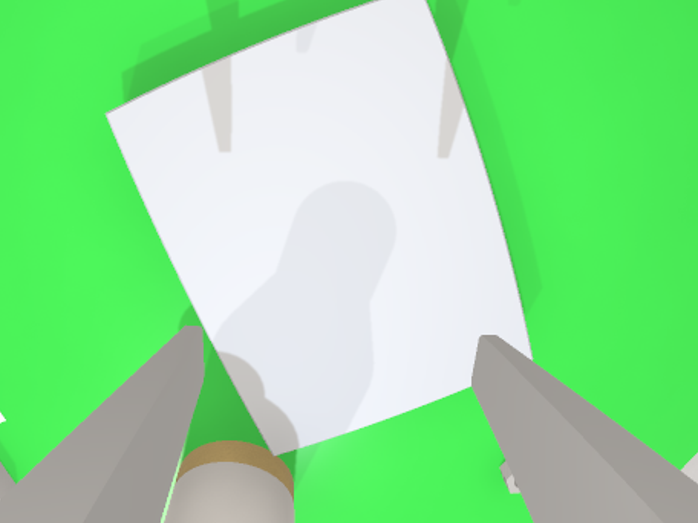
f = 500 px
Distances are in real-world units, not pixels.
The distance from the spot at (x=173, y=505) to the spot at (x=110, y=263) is 0.099 metres.
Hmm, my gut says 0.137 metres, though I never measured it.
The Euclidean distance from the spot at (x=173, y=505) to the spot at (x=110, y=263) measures 0.099 metres.
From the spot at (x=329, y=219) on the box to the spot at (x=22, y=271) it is 0.128 metres.
